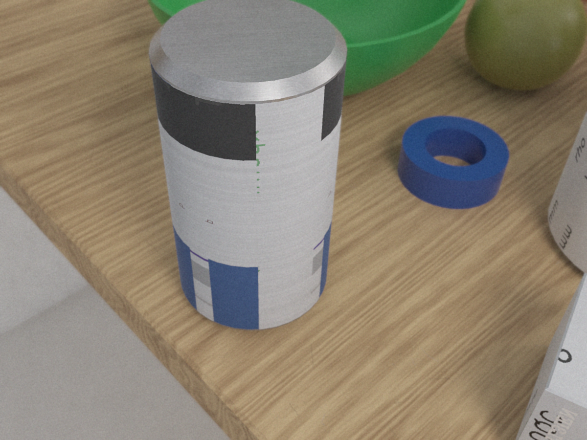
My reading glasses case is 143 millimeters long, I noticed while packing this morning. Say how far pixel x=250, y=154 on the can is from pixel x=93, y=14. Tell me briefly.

The vector from pixel x=250, y=154 on the can to pixel x=93, y=14 has a length of 323 millimeters.

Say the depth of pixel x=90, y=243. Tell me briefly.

In camera coordinates, pixel x=90, y=243 has a depth of 320 millimeters.

